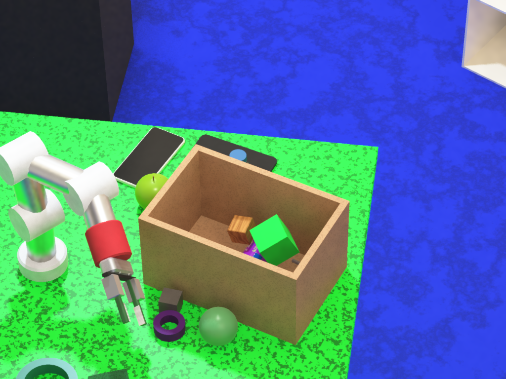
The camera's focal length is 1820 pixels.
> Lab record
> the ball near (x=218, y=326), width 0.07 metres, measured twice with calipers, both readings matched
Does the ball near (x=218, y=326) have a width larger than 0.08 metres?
no

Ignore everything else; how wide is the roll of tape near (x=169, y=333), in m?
0.06 metres

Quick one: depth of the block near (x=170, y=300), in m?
3.33 metres

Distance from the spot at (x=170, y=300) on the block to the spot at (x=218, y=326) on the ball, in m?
0.13 metres

